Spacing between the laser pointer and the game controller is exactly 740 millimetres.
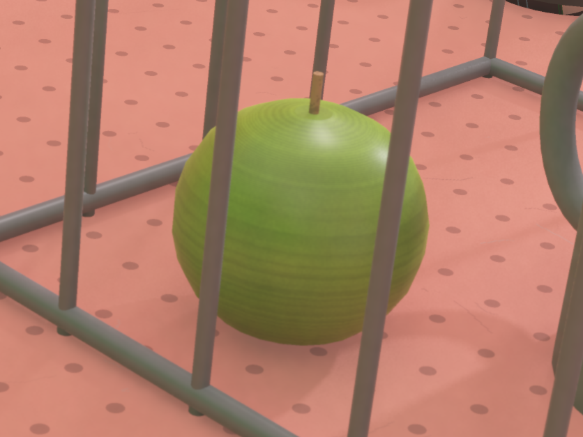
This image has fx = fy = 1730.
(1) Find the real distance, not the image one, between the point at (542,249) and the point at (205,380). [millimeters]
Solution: 140
